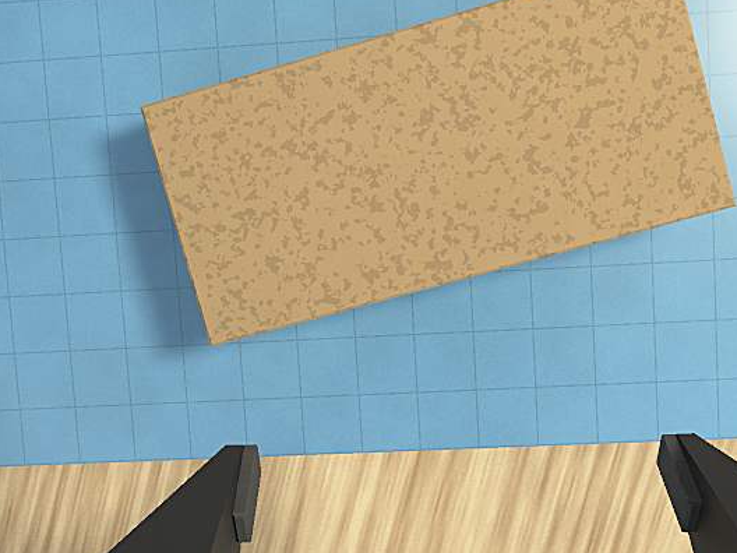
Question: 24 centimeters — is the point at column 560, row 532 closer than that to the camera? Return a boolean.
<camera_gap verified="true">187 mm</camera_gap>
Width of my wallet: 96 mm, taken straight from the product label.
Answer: True

